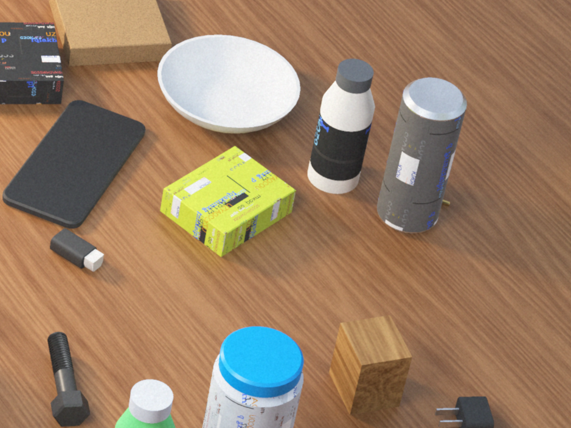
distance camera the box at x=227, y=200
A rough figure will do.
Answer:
2.1 metres
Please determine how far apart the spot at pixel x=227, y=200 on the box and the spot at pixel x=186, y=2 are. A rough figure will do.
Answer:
0.3 metres
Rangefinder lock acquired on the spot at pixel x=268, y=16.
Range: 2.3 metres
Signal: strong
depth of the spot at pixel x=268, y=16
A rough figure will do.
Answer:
2.3 metres
